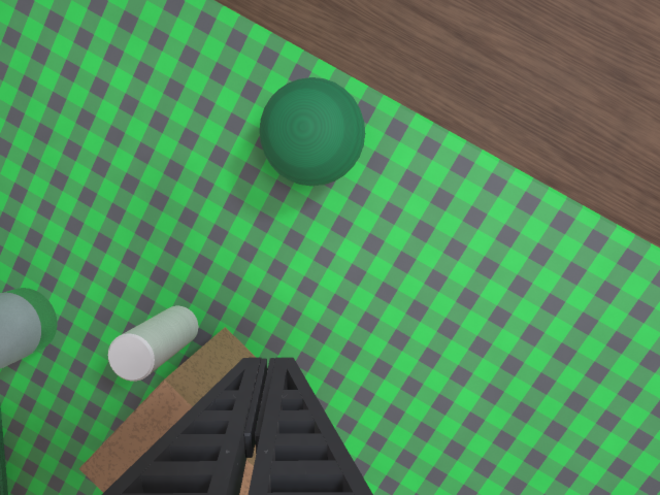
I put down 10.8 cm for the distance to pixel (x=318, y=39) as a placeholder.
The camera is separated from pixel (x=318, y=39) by 91 cm.
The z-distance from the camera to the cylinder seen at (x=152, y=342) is 25.4 cm.
